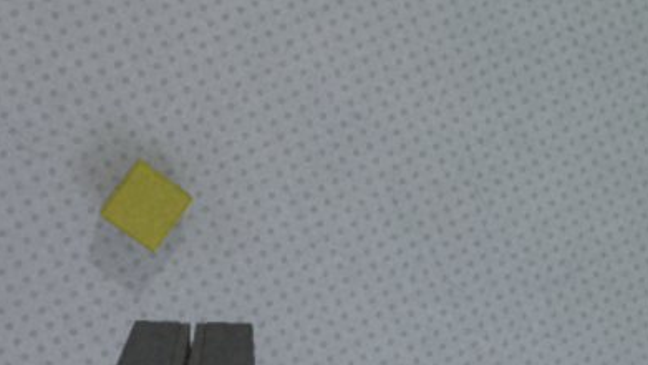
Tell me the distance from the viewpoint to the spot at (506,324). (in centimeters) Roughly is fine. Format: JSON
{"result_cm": 41}
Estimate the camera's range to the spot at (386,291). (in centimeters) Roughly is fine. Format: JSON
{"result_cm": 38}
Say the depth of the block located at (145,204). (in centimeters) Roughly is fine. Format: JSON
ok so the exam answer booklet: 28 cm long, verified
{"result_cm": 31}
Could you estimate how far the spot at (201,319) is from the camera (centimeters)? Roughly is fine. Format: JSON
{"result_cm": 35}
